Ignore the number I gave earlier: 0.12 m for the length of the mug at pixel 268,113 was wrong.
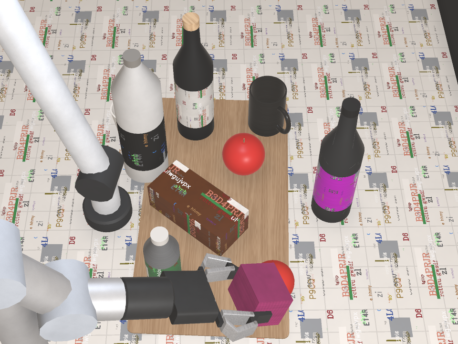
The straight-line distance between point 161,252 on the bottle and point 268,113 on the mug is 0.4 m.
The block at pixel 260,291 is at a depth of 1.052 m.
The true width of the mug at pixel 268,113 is 0.072 m.
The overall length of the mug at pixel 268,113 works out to 0.123 m.
